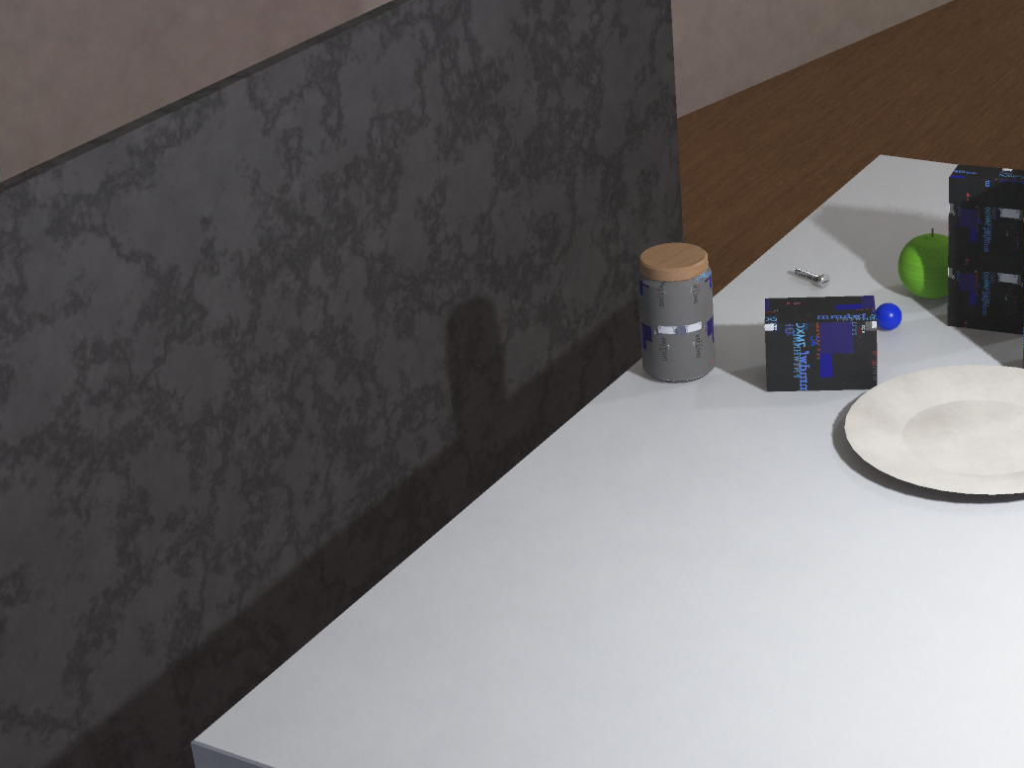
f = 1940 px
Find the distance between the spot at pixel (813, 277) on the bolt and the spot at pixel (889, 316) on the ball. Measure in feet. 0.5 ft
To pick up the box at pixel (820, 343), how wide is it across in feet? 0.4 ft
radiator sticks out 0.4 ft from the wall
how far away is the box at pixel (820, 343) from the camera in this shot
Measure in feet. 6.5 ft
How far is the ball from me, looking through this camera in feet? 6.9 ft
